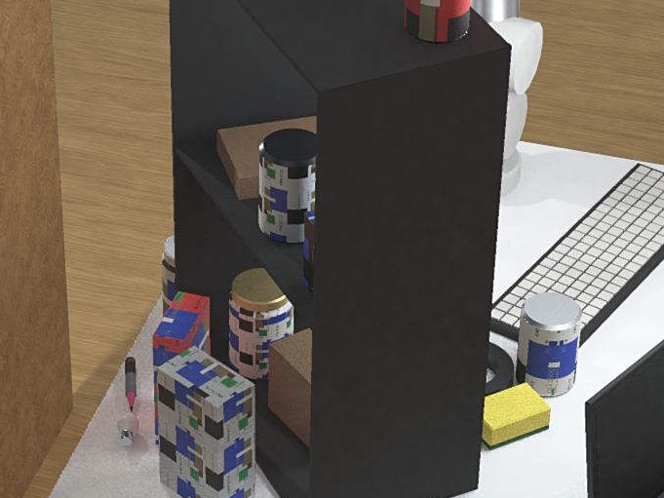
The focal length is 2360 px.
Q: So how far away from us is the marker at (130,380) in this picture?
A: About 2.87 metres from the camera.
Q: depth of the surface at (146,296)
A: The camera is 4.14 metres from the surface at (146,296).
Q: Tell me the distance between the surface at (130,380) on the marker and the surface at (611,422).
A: Around 0.62 metres.
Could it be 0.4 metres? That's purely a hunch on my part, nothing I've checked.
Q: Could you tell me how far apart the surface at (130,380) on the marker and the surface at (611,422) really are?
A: It comes to 0.62 metres.
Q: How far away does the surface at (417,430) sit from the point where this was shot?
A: About 2.65 metres from the camera.
